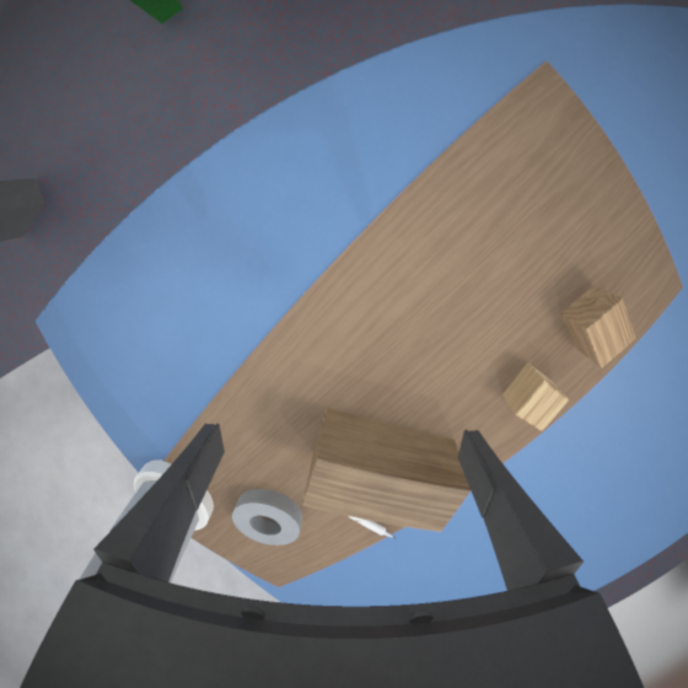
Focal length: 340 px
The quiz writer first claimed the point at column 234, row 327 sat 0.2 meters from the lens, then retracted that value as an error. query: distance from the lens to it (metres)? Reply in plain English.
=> Roughly 0.239 meters.
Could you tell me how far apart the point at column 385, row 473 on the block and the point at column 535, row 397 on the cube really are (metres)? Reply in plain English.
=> The distance is about 0.115 meters.
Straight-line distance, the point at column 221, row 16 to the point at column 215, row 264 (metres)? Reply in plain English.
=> Just about 1.328 meters.
